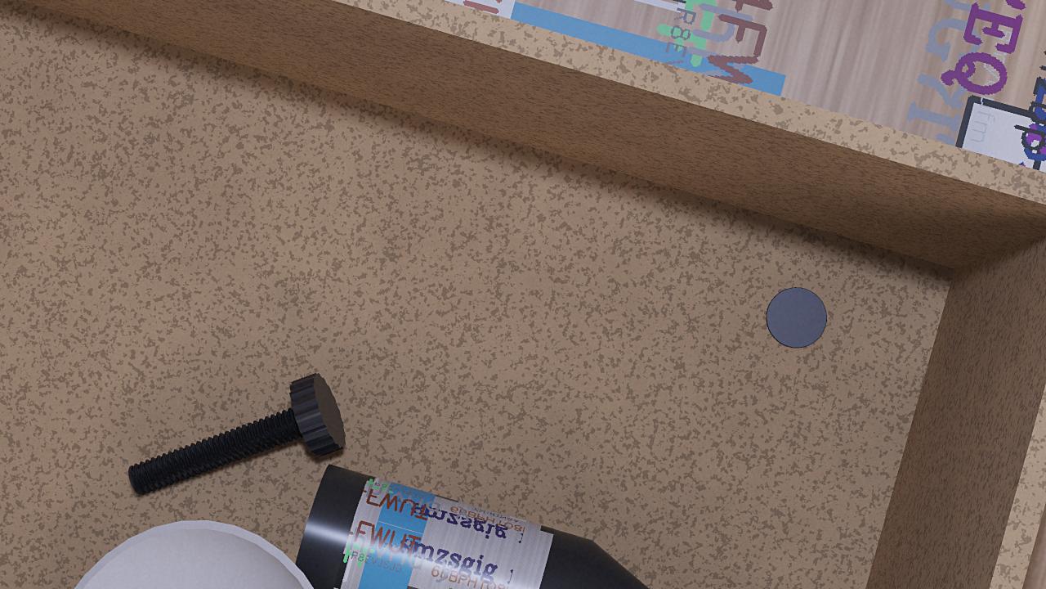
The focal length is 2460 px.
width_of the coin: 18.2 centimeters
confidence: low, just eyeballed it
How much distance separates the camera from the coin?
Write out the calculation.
Physical size: about 2.2 cm
Edge pixels: (766, 317), (826, 317)
Size in pixels = 826 - 766 = 60 px
Depth = focal length * physical size / size in pixels = 2460 * 2.2 / 60 = 90.2 cm
